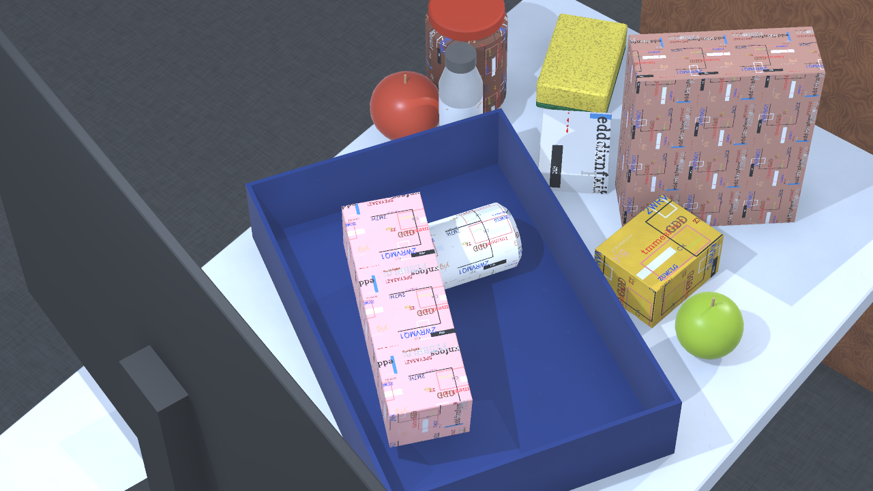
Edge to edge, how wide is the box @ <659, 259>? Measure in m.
0.11
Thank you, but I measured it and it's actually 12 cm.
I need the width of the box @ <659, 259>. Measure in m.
0.12
